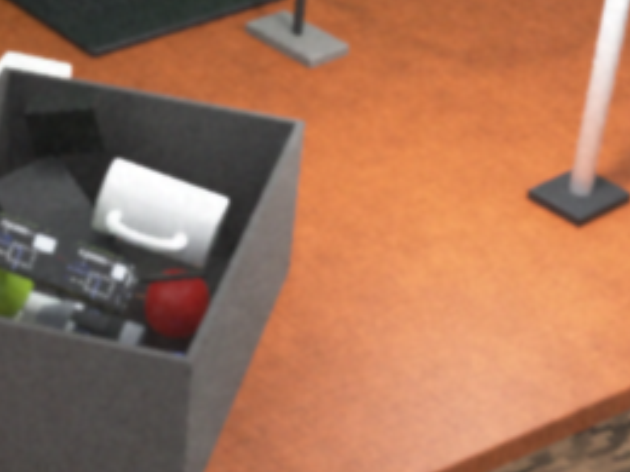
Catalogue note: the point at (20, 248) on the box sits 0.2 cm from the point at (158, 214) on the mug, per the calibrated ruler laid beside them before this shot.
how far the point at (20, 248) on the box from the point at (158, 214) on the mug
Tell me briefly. About 0.2 m, going by the photo. Is 0.2 cm a typo?
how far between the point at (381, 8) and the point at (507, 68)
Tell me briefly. Around 0.2 m.
